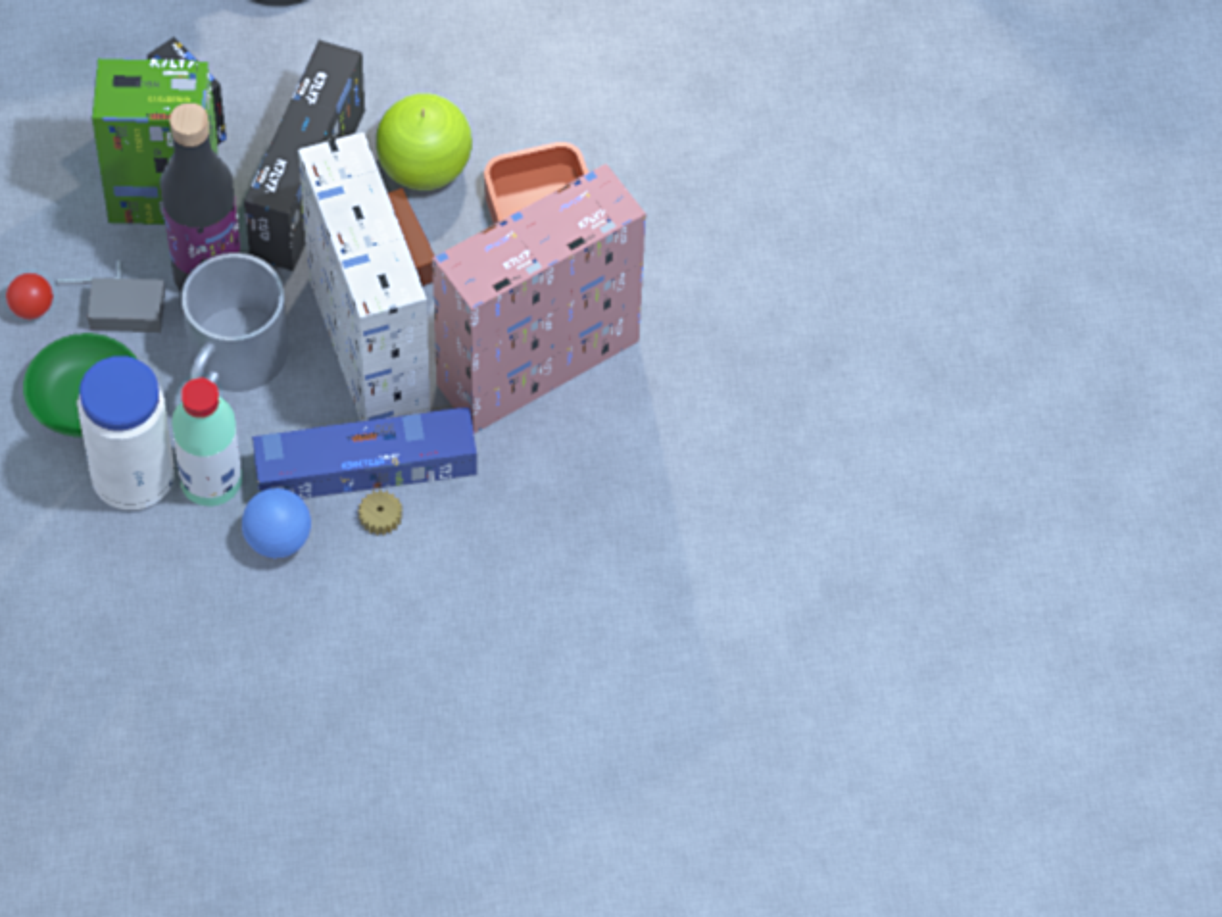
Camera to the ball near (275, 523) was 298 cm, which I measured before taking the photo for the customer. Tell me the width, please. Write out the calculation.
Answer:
Depth = 298.0 cm (your figure)
Edges: (243, 522), (310, 522)
Apparent size = 310 - 243 = 67 px
Focal length ~ 4030 px
Actual size = depth * apparent size / focal length = 298.0 * 67 / 4030 = 5.0 cm
